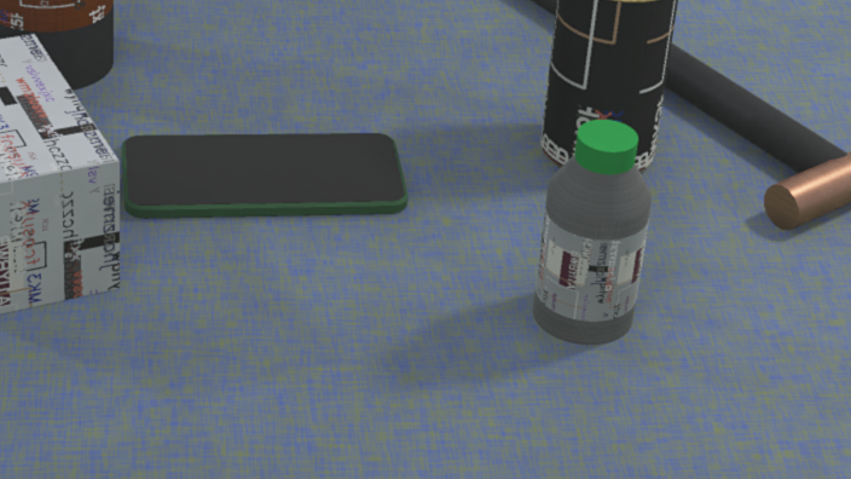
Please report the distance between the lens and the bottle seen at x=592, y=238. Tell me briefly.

The camera is 1077 mm from the bottle seen at x=592, y=238.

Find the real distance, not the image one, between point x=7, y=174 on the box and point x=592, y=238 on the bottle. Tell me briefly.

The distance is about 281 mm.

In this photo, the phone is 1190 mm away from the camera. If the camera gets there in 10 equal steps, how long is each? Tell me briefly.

That would be 119 mm.

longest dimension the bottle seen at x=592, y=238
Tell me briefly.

It's 117 mm long.

